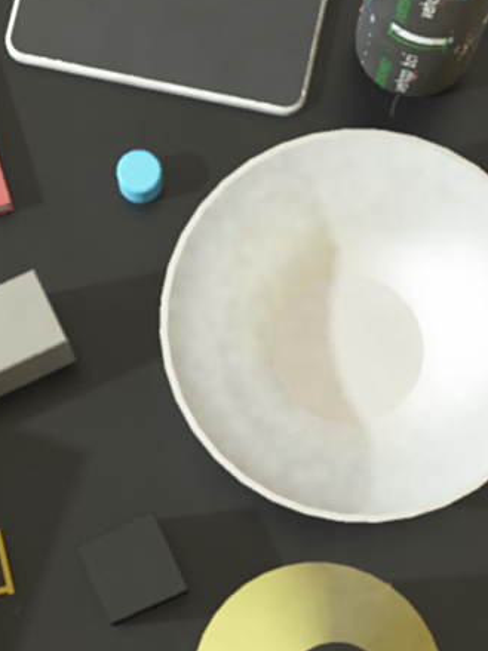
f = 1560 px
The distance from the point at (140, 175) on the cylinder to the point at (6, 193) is 2.7 in.
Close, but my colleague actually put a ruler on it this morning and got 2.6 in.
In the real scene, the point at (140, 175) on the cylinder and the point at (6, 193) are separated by 2.6 in, point to point.
